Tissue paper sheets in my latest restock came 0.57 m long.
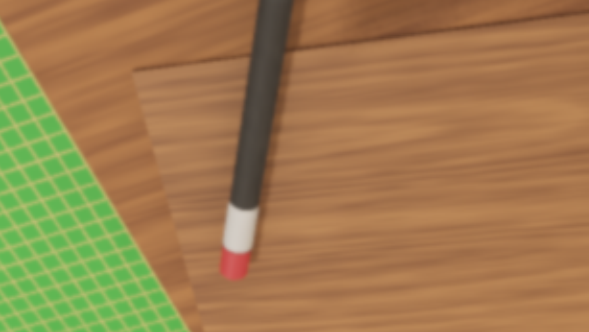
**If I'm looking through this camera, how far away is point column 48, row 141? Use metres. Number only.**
0.958

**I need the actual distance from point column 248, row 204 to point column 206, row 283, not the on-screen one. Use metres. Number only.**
0.042

